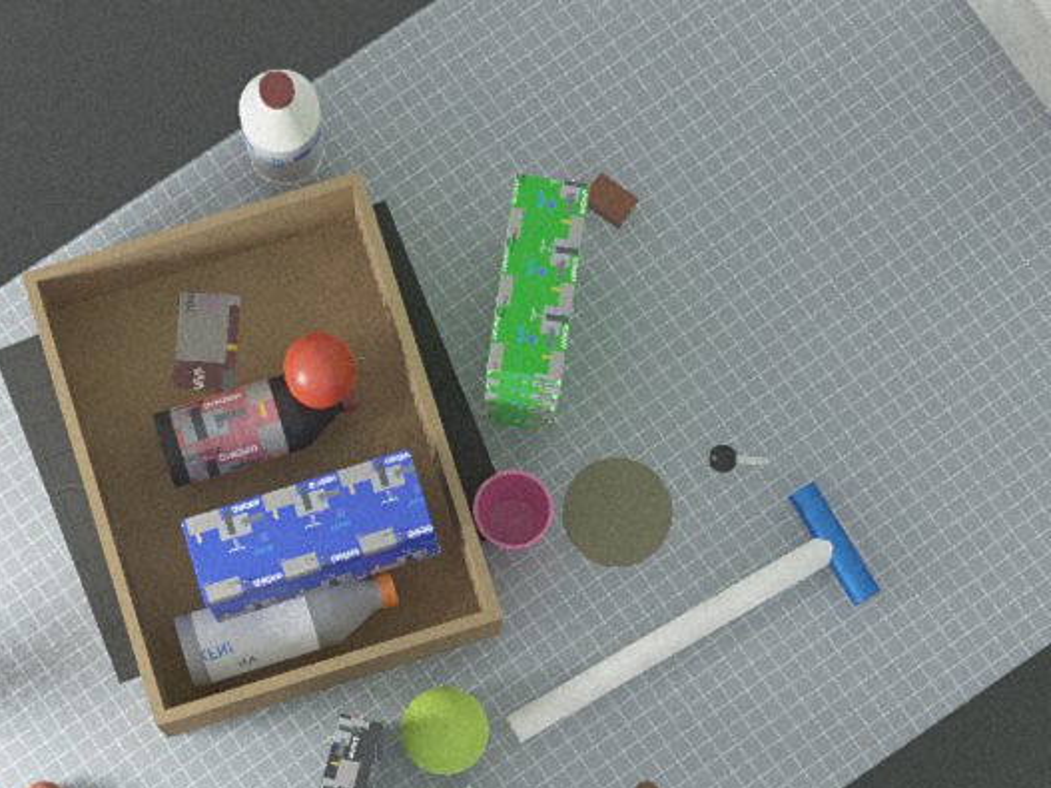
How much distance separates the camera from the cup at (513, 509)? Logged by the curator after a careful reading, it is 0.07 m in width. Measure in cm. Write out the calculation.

True span = 7.0 cm (your figure)
Opposite edges: (475, 510), (551, 510)
Span in pixels = 551 - 475 = 76 px
Focal length ≈ 3150 px
Depth = focal length × true span / span in pixels = 3150 × 7.0 / 76 = 290.1 cm
